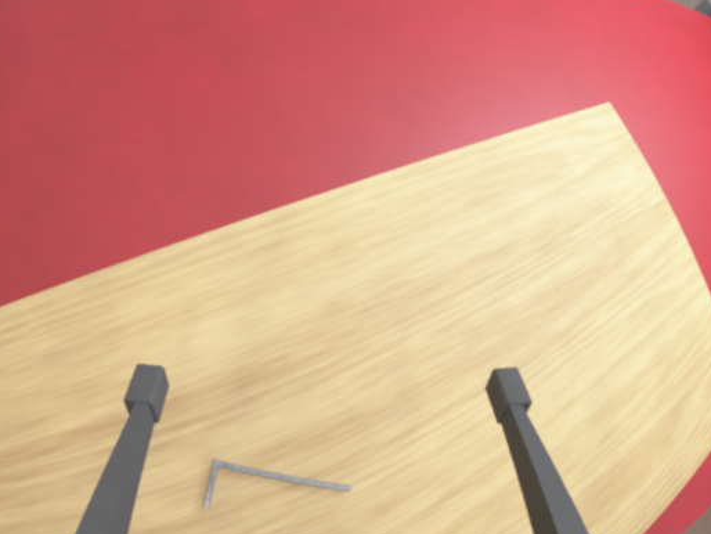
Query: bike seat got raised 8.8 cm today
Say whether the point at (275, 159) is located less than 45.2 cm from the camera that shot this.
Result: Yes.
